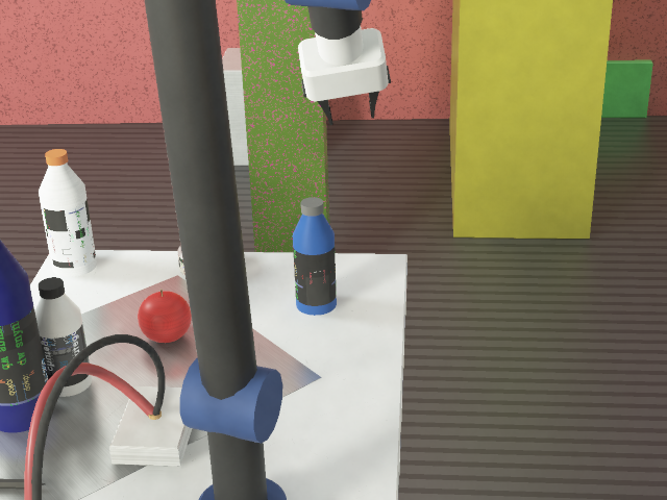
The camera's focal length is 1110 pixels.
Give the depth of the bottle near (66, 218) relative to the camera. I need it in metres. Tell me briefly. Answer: 1.58 m.
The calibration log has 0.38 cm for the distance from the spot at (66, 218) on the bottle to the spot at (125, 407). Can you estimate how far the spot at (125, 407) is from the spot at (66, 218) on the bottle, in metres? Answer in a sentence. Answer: It looks closer to 0.38 m, so I'd double-check that 0.38 cm.
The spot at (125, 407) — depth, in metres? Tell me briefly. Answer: Roughly 1.31 m from the viewpoint.
